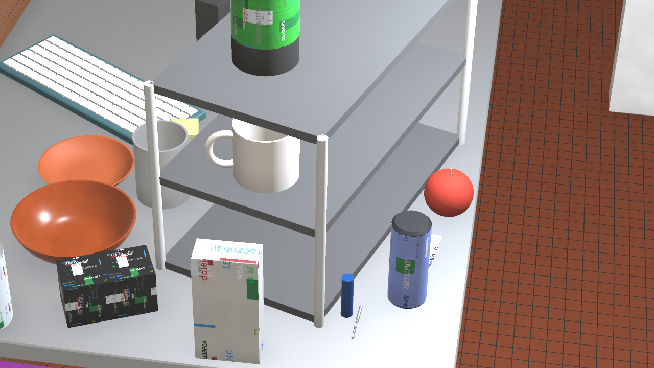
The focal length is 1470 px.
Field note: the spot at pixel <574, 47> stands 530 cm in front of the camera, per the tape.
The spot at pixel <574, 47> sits 530 cm from the camera.
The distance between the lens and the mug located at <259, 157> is 256 cm.
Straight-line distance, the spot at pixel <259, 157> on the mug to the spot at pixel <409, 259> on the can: 32 cm.
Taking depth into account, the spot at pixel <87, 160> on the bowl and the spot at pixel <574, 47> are 270 cm apart.
